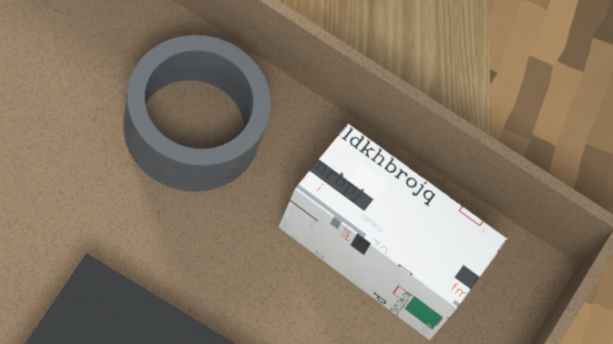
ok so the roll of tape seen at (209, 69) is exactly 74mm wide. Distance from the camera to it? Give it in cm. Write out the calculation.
Physical span ≈ 7.4 cm (your figure)
Edge pixels: (128, 90), (262, 135)
Span in the image = √((262 - 128)² + (135 - 90)²) = 141 px
Focal length ≈ 1510 px
Depth = focal length · physical span / span in the image = 1510 · 7.4 / 141 = 79.2 cm
